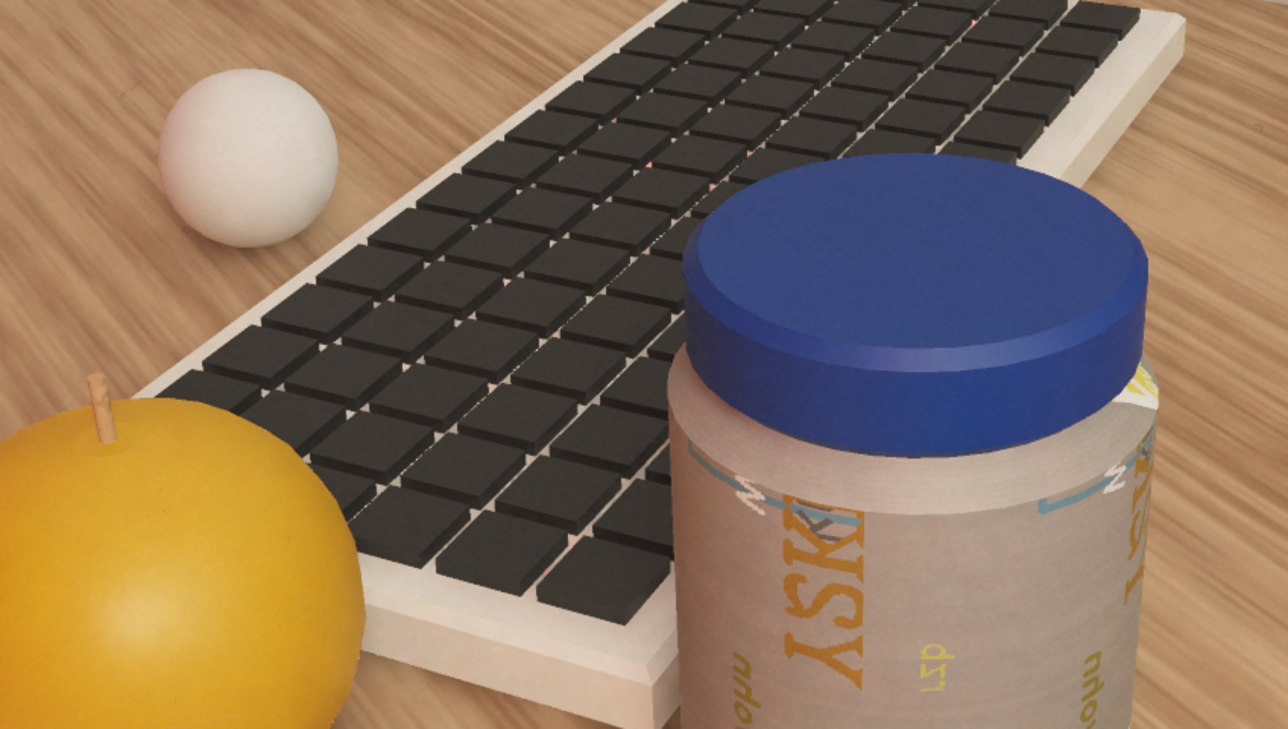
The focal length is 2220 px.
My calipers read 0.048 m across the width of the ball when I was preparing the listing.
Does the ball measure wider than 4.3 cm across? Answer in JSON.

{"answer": true}

